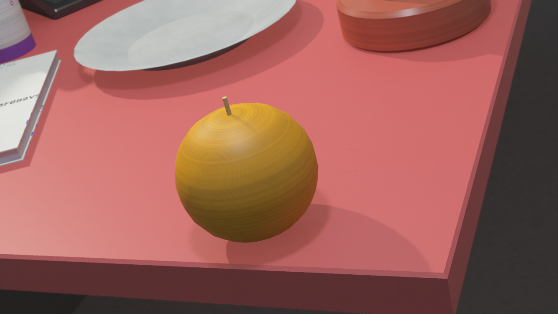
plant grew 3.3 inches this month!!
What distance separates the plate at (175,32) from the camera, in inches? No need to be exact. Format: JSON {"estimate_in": 31}
